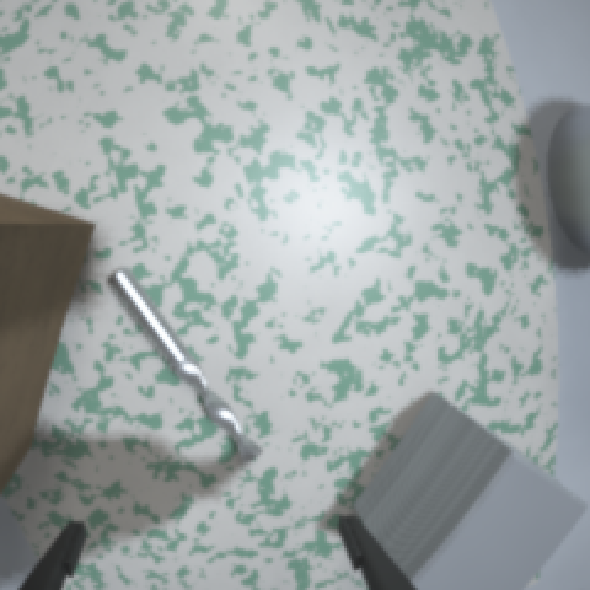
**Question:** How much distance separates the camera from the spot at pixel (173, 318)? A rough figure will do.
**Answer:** approx. 15 cm

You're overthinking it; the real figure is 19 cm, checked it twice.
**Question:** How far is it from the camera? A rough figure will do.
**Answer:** 19 cm

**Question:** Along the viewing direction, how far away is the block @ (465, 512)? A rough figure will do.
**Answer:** approx. 16 cm

